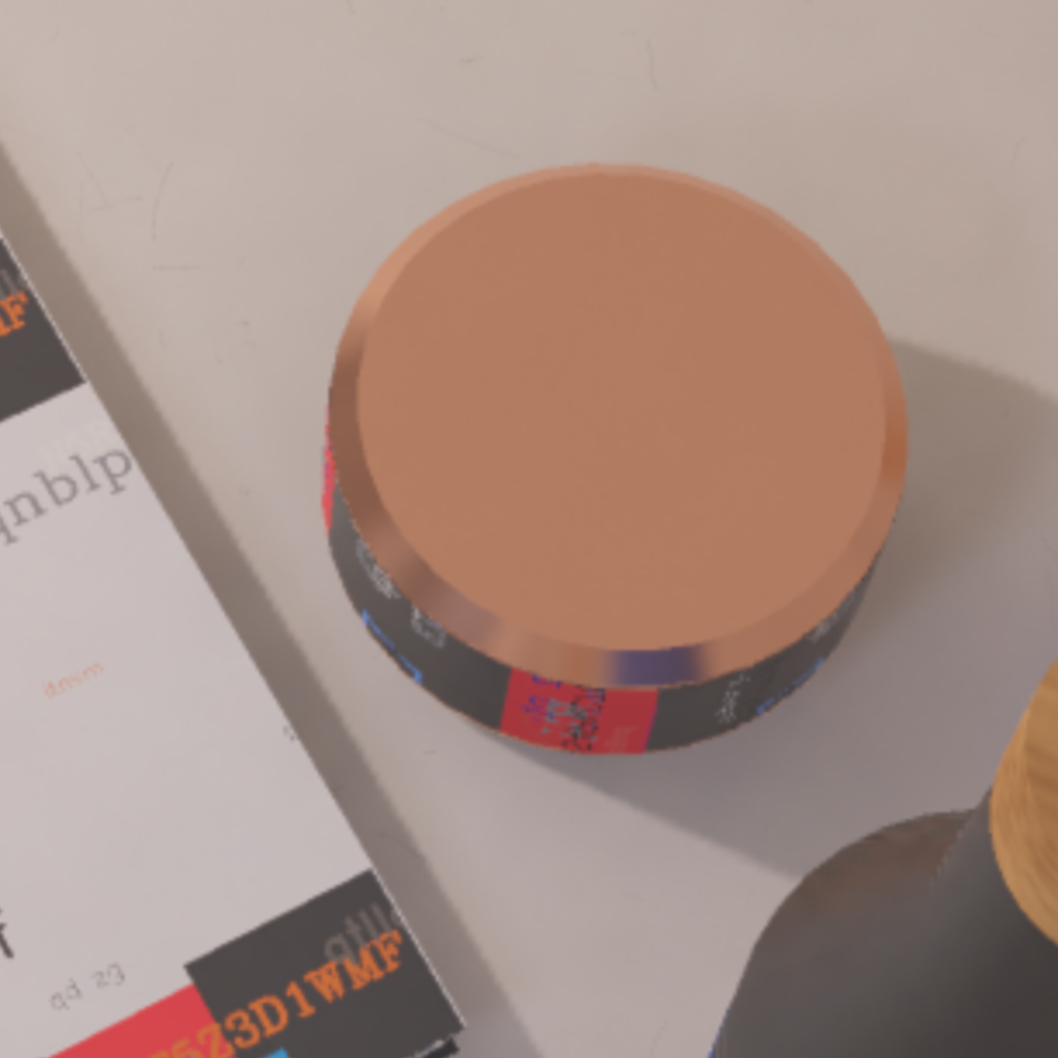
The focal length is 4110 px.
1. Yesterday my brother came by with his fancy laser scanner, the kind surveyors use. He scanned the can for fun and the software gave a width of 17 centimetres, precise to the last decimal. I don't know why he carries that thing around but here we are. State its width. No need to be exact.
17 centimetres.
